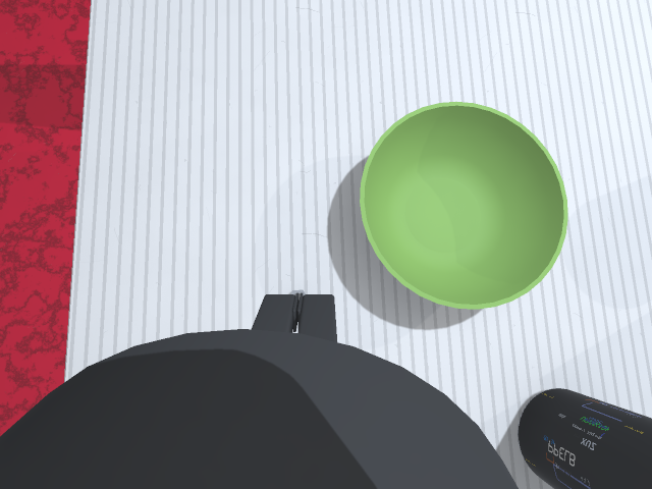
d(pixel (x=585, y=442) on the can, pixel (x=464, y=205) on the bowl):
16.6 cm
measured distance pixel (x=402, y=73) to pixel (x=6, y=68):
141.8 cm
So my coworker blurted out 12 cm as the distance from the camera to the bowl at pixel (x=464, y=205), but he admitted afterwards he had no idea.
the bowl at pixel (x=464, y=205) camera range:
27.6 cm
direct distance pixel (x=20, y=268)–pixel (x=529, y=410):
129.8 cm
